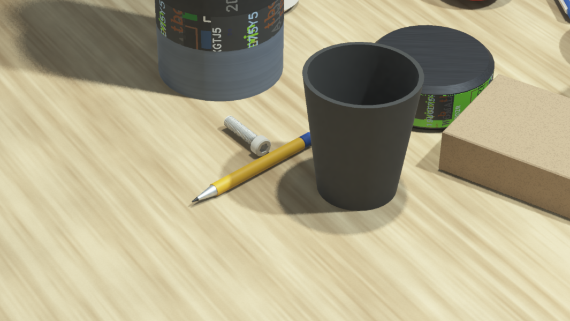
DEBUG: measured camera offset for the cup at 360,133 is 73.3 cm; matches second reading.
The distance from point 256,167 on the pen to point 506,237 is 15.5 cm.
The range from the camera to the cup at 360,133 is 73.3 cm.
